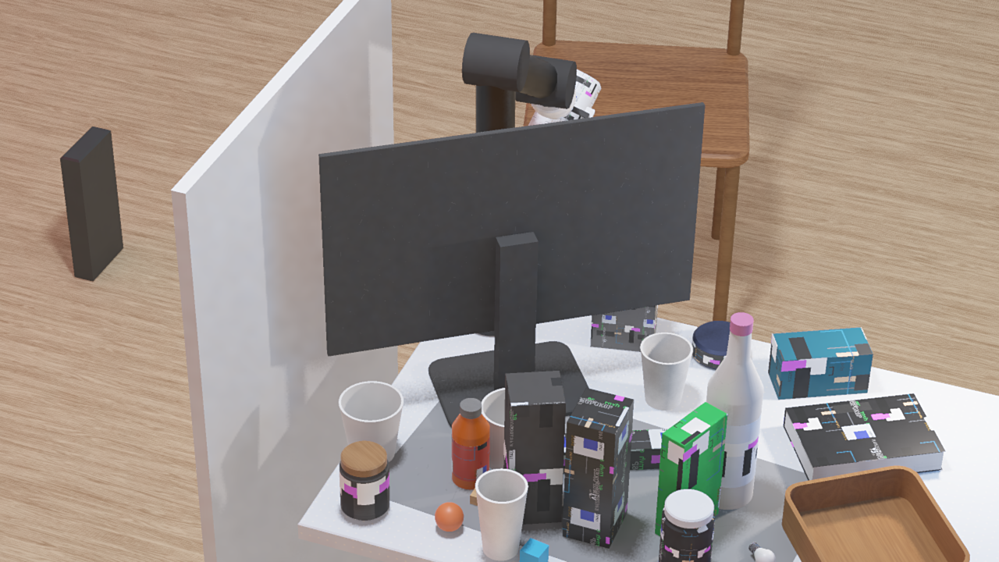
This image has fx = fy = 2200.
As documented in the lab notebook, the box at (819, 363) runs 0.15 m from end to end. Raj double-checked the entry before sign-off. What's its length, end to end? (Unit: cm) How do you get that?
True size ≈ 15.0 cm (as stated)
There's nothing to calculate: the length is 15.0 cm.
